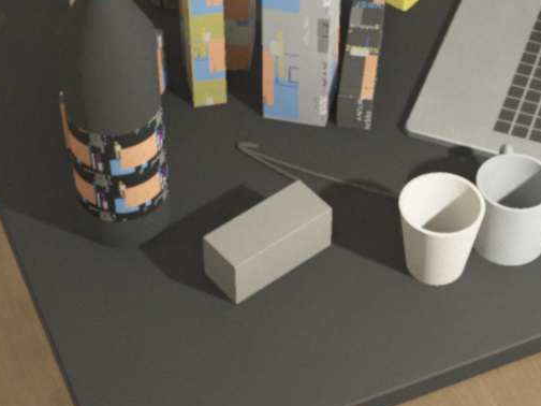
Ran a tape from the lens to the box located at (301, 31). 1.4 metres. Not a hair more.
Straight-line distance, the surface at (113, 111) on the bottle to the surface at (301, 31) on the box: 0.24 metres.
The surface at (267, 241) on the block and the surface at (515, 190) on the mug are 0.25 metres apart.
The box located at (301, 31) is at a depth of 1.4 metres.
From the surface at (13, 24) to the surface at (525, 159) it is 0.59 metres.
